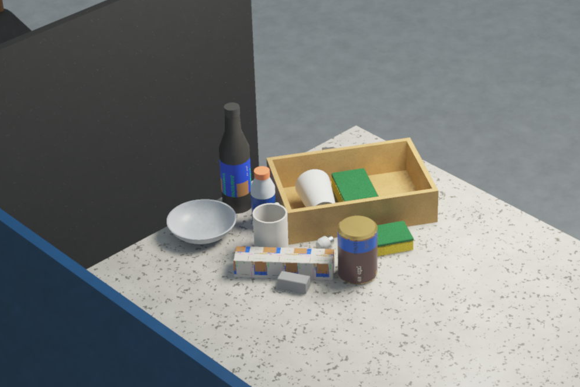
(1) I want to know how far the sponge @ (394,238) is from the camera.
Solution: 9.3 ft.
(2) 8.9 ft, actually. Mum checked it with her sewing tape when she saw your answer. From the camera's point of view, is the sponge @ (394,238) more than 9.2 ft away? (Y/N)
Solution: N.
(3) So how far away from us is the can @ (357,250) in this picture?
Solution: 8.5 ft.
